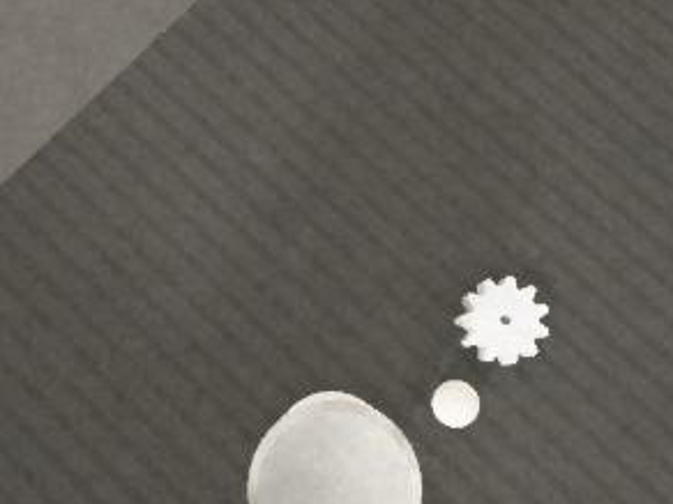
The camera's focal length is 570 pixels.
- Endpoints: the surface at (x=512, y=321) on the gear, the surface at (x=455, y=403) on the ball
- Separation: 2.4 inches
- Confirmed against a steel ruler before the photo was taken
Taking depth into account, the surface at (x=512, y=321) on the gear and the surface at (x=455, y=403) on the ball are 2.4 inches apart.
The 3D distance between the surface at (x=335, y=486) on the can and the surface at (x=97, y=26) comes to 48.4 inches.
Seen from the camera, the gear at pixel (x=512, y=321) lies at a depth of 12.9 inches.
